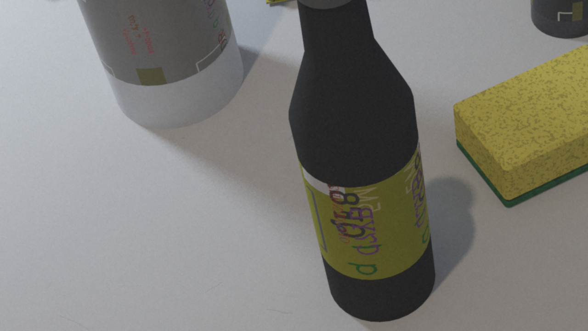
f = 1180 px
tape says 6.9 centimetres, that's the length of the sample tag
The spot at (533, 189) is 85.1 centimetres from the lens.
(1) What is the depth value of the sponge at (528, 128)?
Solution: 83.9 centimetres
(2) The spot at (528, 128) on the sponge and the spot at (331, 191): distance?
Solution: 19.9 centimetres
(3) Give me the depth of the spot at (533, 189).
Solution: 85.1 centimetres
